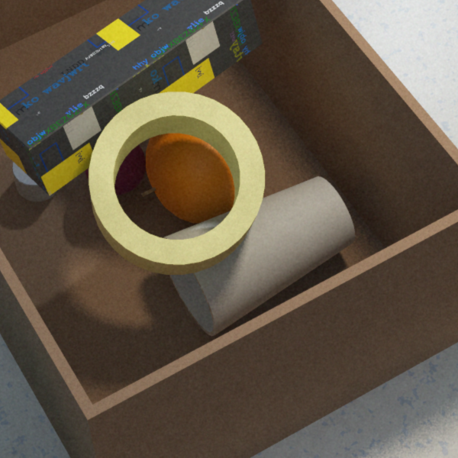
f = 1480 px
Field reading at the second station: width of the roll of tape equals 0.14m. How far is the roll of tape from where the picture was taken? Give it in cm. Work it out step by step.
True size ~ 14.0 cm (from the question)
Edges: (88, 183), (264, 183)
Apparent size = 264 - 88 = 176 px
Depth = focal length * true size / apparent size = 1480 * 14.0 / 176 = 117.7 cm
